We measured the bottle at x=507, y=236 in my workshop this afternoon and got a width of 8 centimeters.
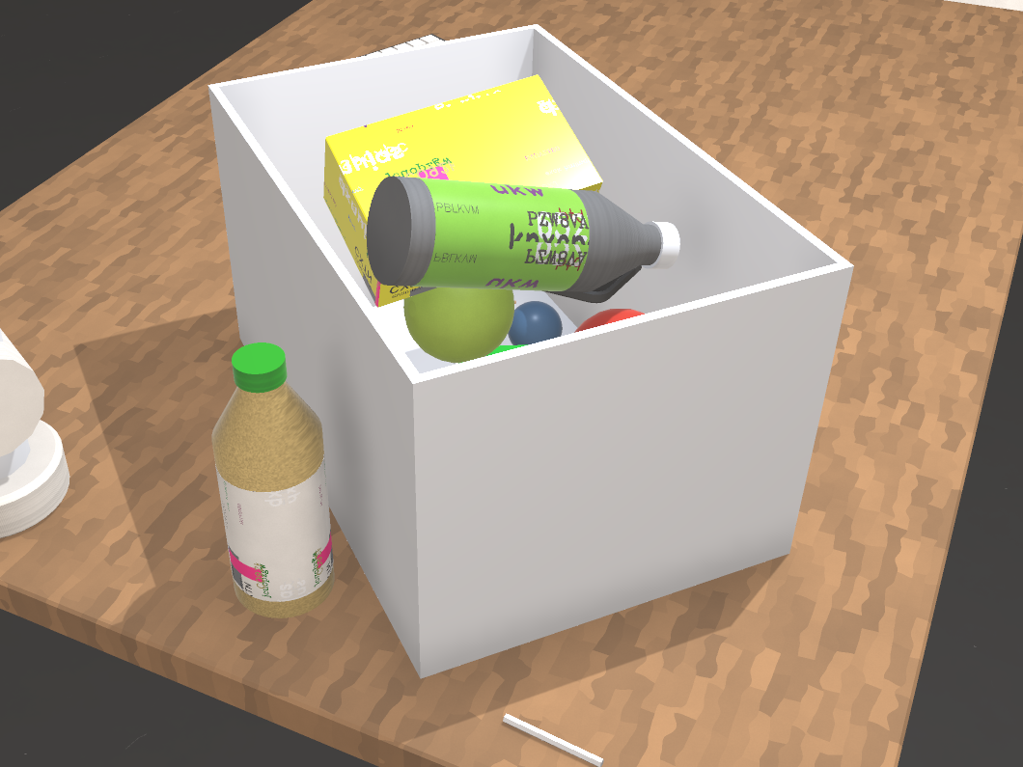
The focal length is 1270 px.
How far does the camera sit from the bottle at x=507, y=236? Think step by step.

True span ≈ 8.0 cm (as stated)
Edge pixels: (521, 290), (525, 185)
Span in the image = √((525 - 521)² + (290 - 185)²) = 105 px
Depth = focal length × true span / span in the image = 1270 × 8.0 / 105 = 96.8 cm
